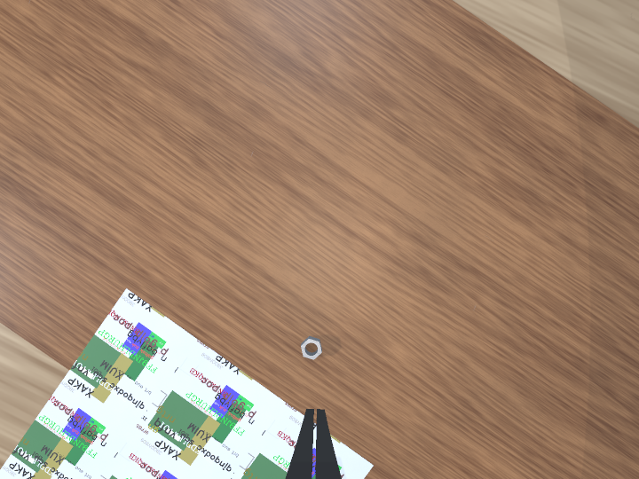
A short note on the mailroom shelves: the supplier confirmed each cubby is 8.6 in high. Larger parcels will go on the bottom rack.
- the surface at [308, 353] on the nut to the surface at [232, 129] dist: 6.3 in
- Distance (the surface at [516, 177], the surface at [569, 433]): 7 in
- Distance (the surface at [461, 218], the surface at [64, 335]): 11.2 in
